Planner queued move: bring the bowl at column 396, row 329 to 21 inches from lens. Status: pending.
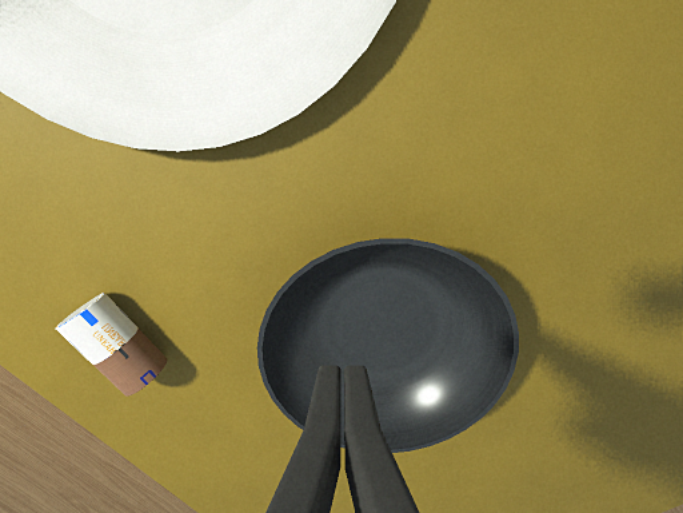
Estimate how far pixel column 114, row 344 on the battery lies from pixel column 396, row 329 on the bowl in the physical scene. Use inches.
around 7 inches
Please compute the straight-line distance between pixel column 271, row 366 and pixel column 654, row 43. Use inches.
around 10.7 inches
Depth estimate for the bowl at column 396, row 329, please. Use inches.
around 10.6 inches
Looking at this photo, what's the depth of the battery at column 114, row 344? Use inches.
around 9.7 inches
